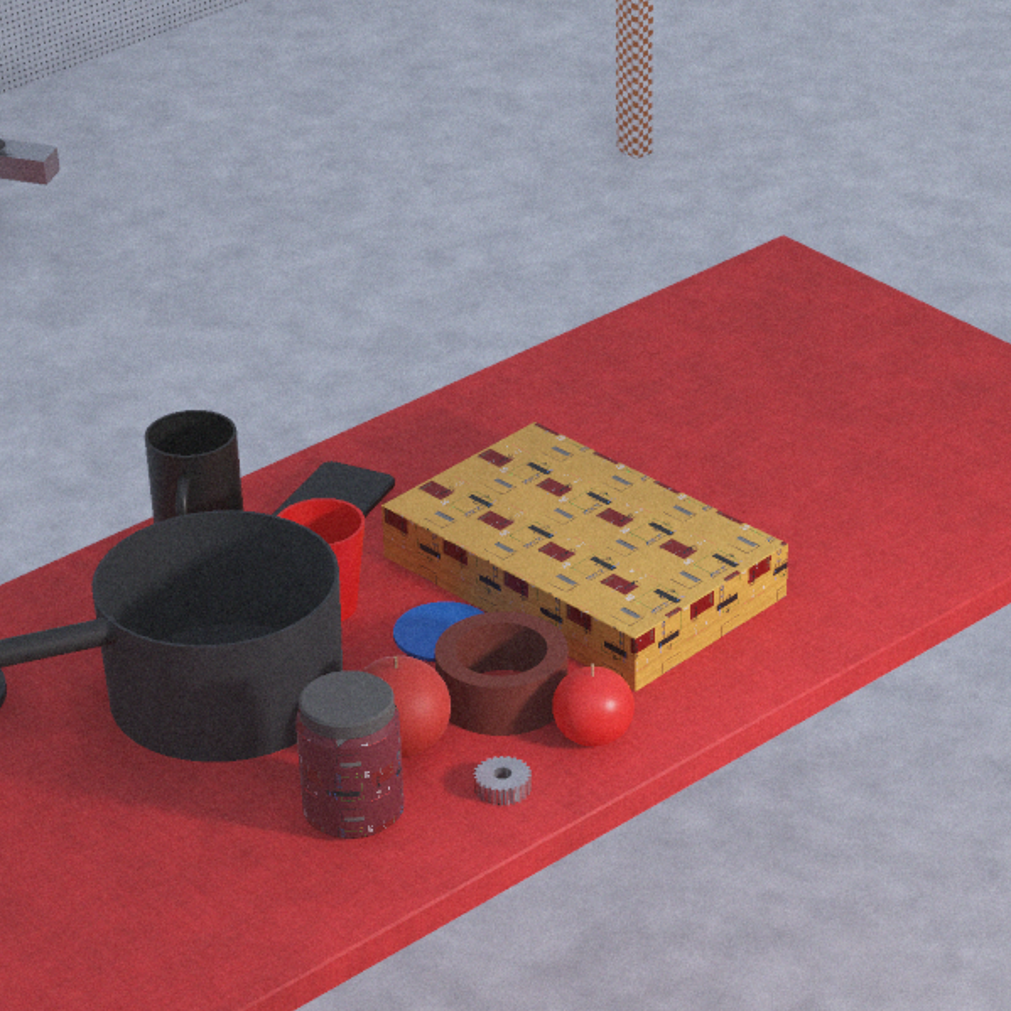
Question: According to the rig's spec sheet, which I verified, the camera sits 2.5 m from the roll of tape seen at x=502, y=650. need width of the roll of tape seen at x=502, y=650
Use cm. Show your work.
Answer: Distance = 250.0 cm (given)
Edge pixels: (437, 673), (567, 673)
Span in pixels = 567 - 437 = 130 px
Focal length: about 3090 px
Real span = distance * span in pixels / focal length = 250.0 * 130 / 3090 = 10.5 cm
